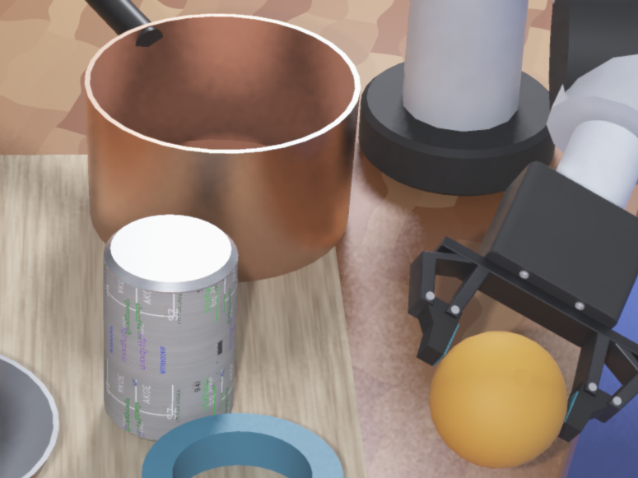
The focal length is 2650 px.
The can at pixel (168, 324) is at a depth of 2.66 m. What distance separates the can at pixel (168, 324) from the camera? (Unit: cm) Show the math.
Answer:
Depth ≈ 266.0 cm (given)
No estimate is needed, so the answer is 266.0 cm.
